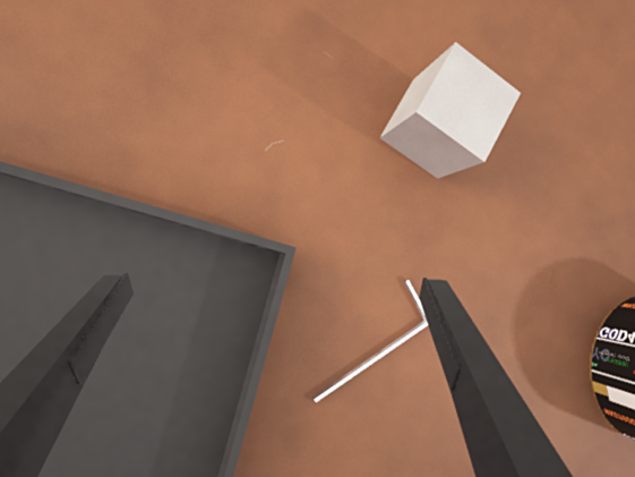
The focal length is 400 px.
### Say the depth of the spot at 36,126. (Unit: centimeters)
16.9

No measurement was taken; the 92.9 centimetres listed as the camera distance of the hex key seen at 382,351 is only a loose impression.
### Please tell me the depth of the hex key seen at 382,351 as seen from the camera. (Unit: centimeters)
20.2

